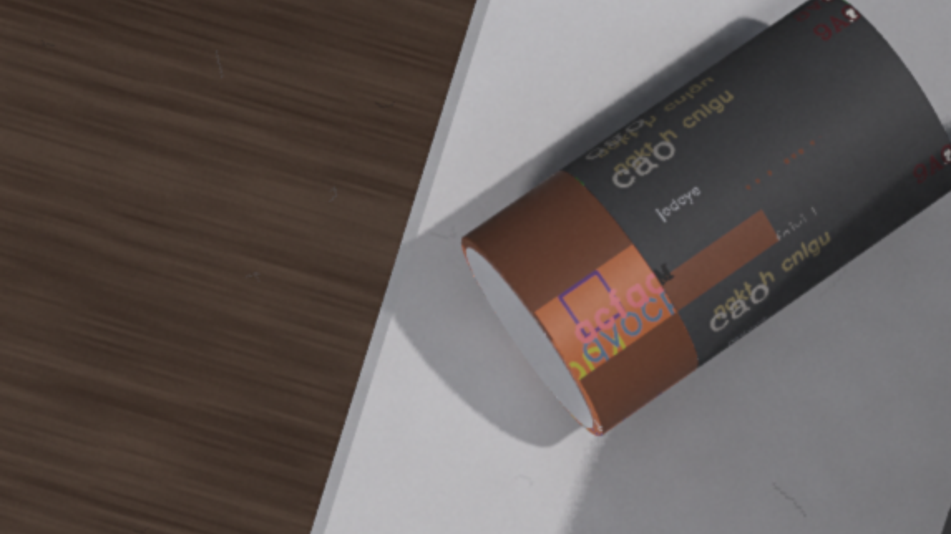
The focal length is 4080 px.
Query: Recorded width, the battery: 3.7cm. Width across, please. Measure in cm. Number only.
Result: 3.7
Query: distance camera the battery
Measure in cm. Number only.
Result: 62.5
